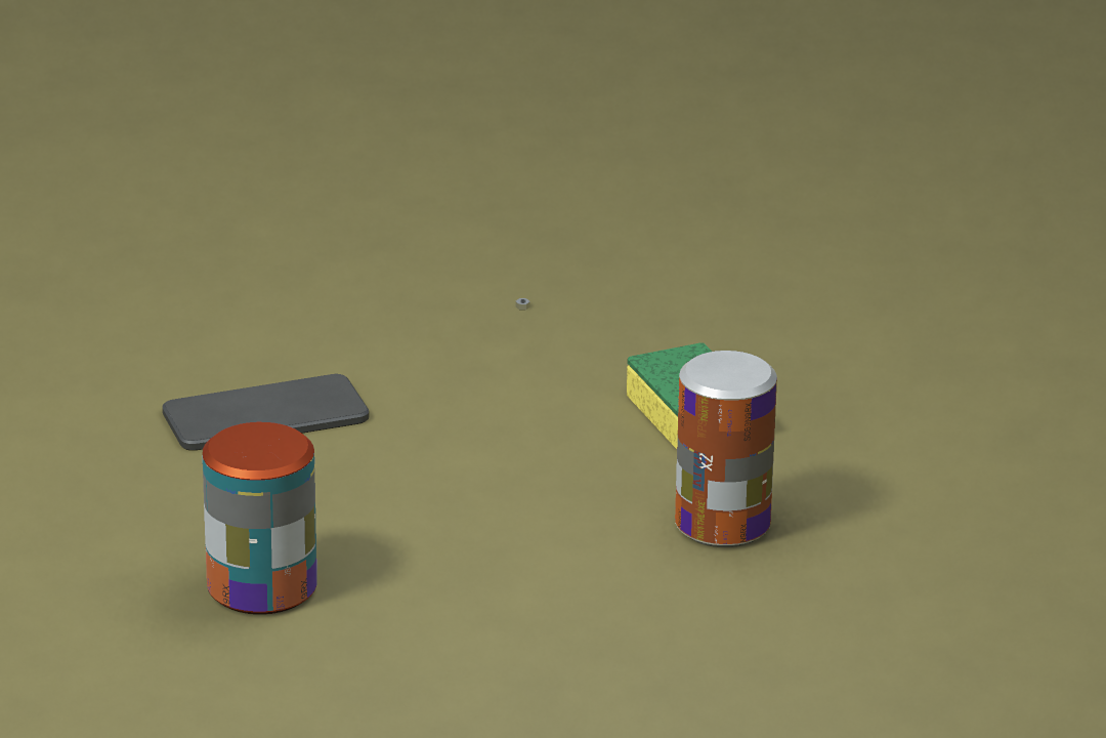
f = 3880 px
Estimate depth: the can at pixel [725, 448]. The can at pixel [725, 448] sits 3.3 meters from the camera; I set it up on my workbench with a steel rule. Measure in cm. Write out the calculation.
Distance from the camera ≈ 330.0 cm (given)
Answer: 330.0 cm
